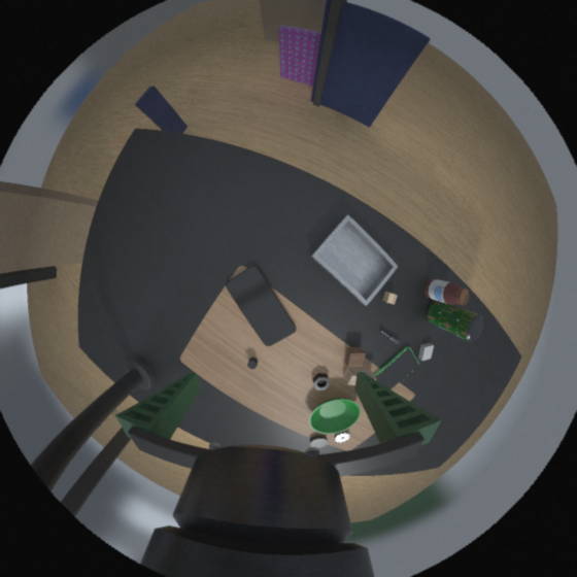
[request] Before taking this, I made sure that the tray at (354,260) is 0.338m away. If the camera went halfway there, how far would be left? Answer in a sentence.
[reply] It works out to 0.169m.
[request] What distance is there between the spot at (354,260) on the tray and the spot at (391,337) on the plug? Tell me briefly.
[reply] Straight line: 0.178m.
